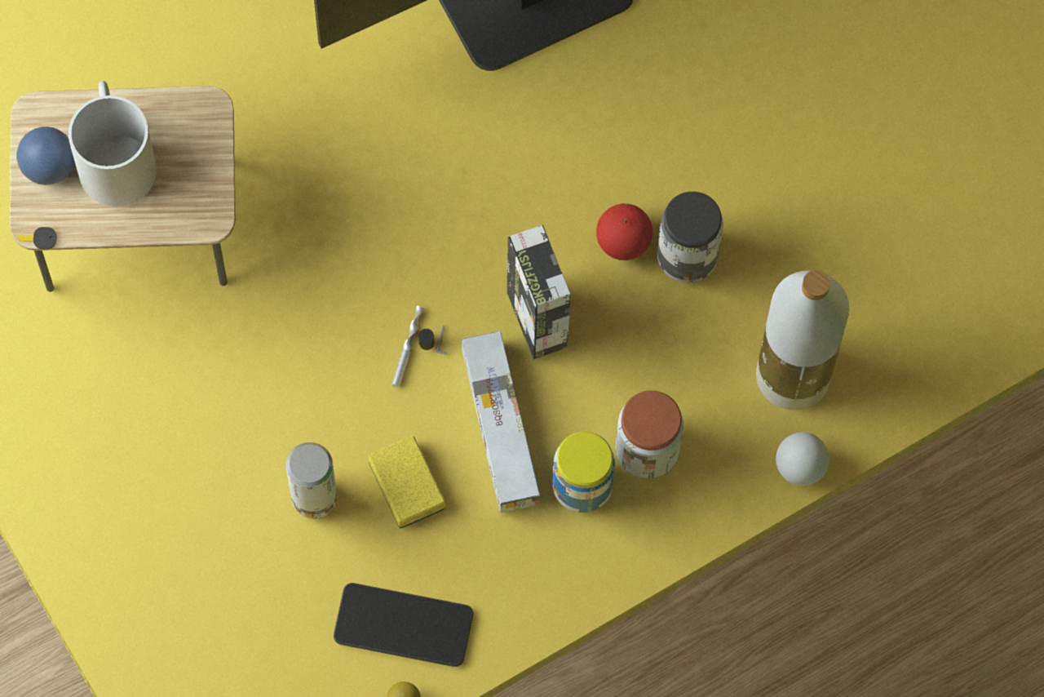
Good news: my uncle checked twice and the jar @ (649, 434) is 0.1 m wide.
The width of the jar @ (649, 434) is 0.1 m.
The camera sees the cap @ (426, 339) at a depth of 5.75 m.
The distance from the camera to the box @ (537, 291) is 5.55 m.
